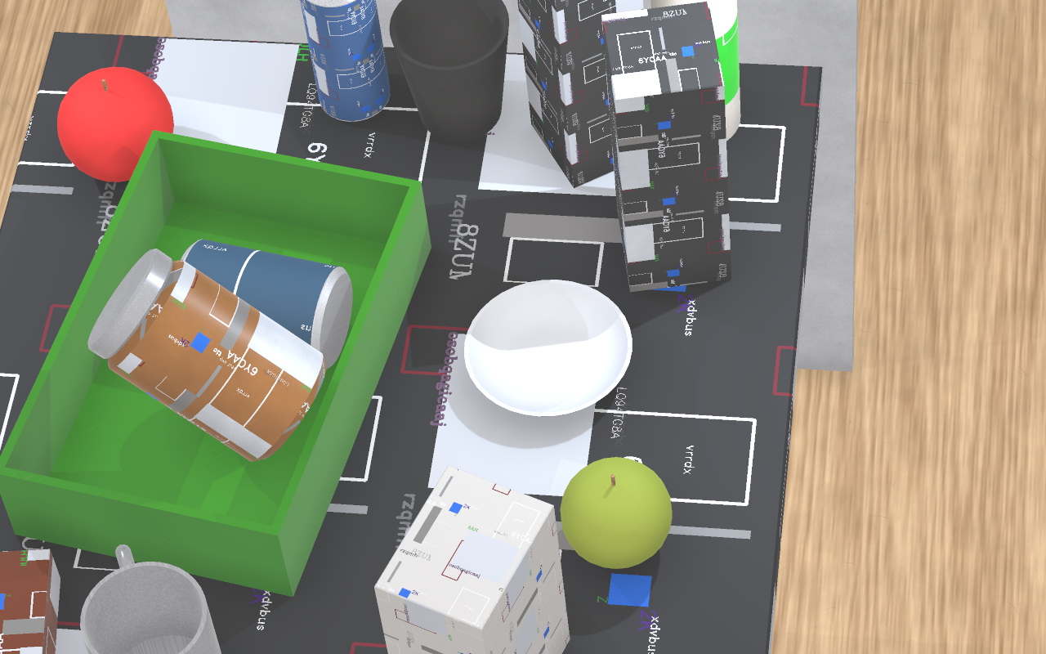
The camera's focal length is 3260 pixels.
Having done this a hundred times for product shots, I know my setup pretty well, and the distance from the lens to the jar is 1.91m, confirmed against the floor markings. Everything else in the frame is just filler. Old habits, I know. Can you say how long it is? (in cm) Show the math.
Distance from the camera ≈ 191.0 cm (your figure)
Edge pixels: (113, 292), (302, 418)
Span in pixels = √((302 − 113)² + (418 − 292)²) = 227 px
Real span = distance from the camera × span in pixels ÷ focal length = 191.0 × 227 ÷ 3260 = 13.3 cm
